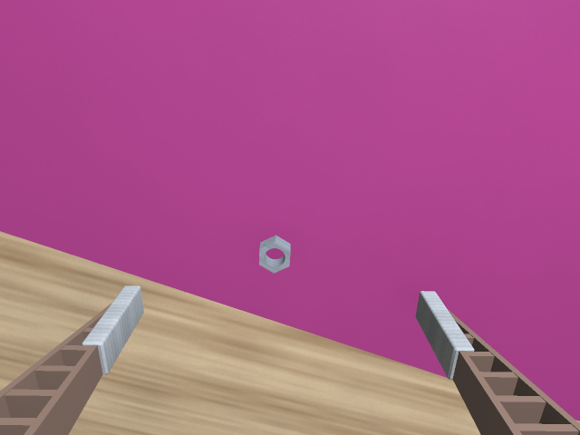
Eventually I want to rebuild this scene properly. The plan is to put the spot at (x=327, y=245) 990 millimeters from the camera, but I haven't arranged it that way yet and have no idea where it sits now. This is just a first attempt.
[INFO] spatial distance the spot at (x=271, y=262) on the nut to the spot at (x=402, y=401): 81 millimeters
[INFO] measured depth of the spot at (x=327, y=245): 125 millimeters
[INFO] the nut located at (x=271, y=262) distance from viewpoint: 124 millimeters
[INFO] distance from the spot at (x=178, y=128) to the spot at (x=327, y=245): 58 millimeters
